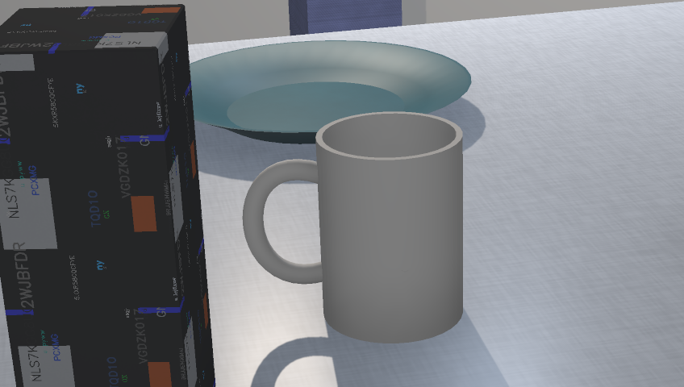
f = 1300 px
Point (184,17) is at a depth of 20.2 inches.
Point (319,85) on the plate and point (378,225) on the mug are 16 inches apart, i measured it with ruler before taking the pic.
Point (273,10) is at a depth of 146.4 inches.
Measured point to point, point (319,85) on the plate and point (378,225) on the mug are 16 inches apart.
